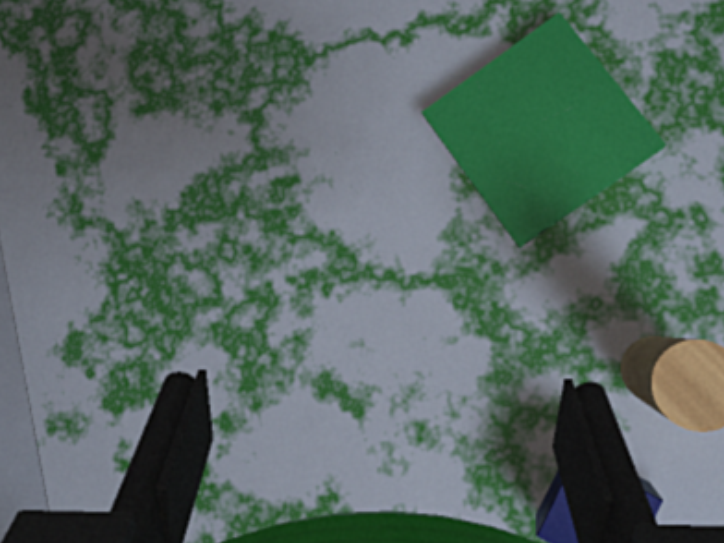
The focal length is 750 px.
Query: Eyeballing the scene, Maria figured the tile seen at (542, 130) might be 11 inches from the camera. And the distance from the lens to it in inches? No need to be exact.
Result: I'd say 10 inches.
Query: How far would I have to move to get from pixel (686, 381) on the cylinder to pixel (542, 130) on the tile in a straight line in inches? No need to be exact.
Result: About 4 inches, straight-line.
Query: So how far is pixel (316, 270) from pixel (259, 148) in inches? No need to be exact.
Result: About 2 inches.
